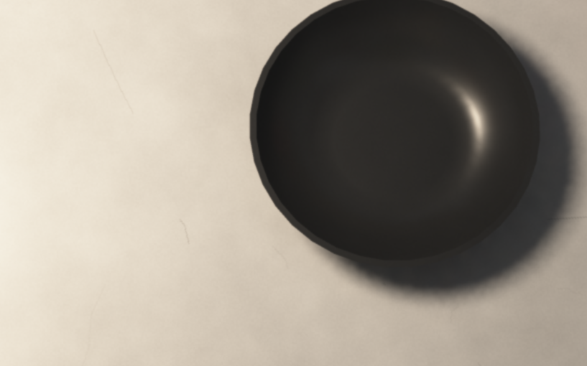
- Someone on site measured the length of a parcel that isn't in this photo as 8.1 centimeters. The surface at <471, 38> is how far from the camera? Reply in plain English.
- The camera depth at the surface at <471, 38> is 92.7 centimeters.
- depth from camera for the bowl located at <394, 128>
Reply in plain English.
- Along the camera's viewing axis, the bowl located at <394, 128> is 93.1 centimeters out.
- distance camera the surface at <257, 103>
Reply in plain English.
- The distance between the lens and the surface at <257, 103> is 91 centimeters.
